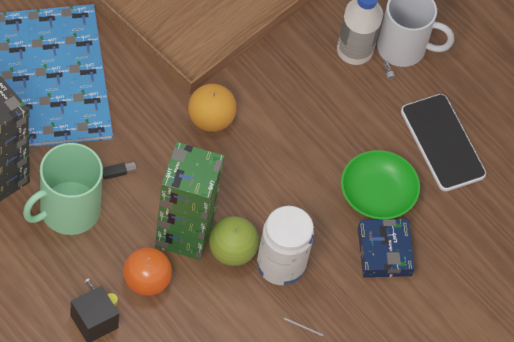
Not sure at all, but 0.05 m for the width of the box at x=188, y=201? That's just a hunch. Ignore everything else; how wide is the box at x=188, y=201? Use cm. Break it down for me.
Depth ≈ 285.6 cm
Endpoints: (160, 193), (215, 208)
Size in the image = √((215 − 160)² + (208 − 193)²) = 57 px
Focal length ≈ 2050 px
Real size = depth × size in the image / focal length = 285.6 × 57 / 2050 = 7.9 cm
